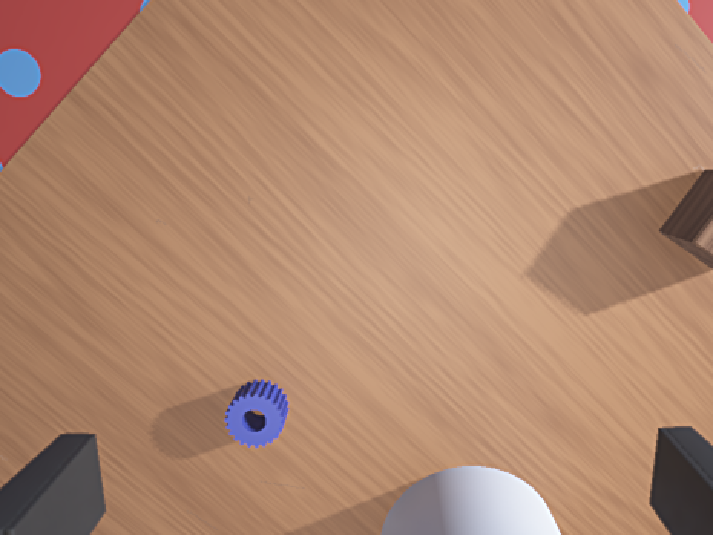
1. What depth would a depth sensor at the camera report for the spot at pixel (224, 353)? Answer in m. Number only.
0.298
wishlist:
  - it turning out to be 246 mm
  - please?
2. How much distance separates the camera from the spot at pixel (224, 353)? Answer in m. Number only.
0.298
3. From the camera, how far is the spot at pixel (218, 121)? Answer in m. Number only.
0.278
